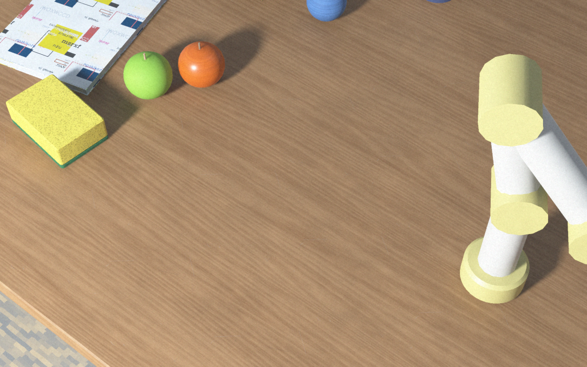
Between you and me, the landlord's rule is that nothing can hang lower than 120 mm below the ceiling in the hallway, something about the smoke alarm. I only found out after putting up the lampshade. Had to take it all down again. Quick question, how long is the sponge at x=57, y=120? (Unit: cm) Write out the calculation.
Depth: about 113.3 cm
Edges: (25, 89), (90, 150)
Apparent size = sqrt((90 - 25)^2 + (150 - 89)^2) = 89 px
Focal length: about 900 px
Physical size = depth * apparent size / focal length = 113.3 * 89 / 900 = 11.2 cm
